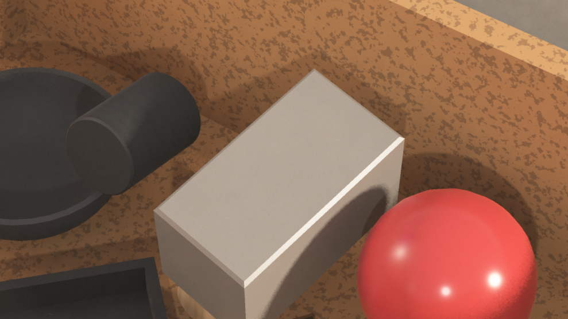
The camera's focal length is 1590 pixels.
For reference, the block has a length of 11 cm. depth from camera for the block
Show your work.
Real size ≈ 11.0 cm (from the question)
Endpoints: (185, 292), (372, 114)
Size in the image = √((372 - 185)² + (292 - 114)²) = 258 px
Distance = focal length · real size / size in the image = 1590 · 11.0 / 258 = 67.8 cm
